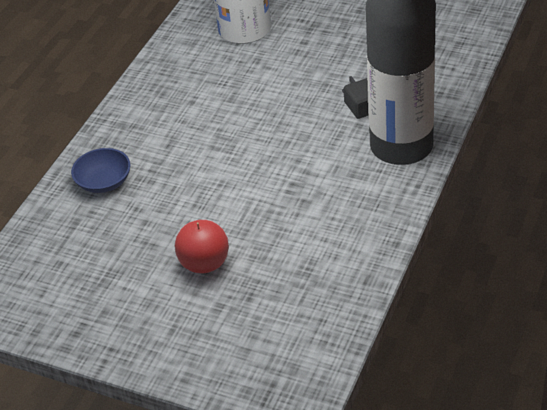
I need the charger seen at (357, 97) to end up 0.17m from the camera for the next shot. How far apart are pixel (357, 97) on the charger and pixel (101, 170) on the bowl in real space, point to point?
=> The vector from pixel (357, 97) on the charger to pixel (101, 170) on the bowl has a length of 0.37m.
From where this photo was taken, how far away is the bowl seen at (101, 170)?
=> Relative to the camera, the bowl seen at (101, 170) sits at a depth of 1.65m.
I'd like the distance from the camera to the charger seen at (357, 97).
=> The charger seen at (357, 97) has a depth from the camera of 1.67m.
